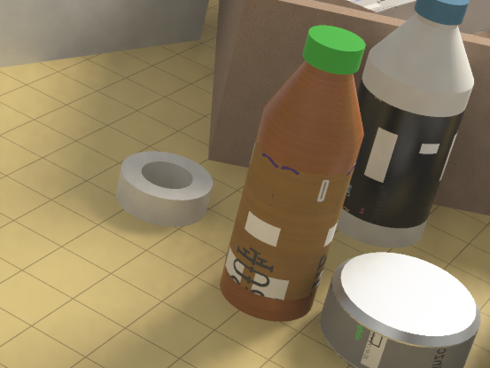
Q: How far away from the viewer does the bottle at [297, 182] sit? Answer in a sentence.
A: The camera is separated from the bottle at [297, 182] by 0.66 m.
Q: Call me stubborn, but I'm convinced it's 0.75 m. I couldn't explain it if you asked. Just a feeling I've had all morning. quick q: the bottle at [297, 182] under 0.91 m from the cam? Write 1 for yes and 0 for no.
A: 1
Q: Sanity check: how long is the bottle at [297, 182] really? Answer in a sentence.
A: Along its longest axis, the bottle at [297, 182] measures 0.17 m.
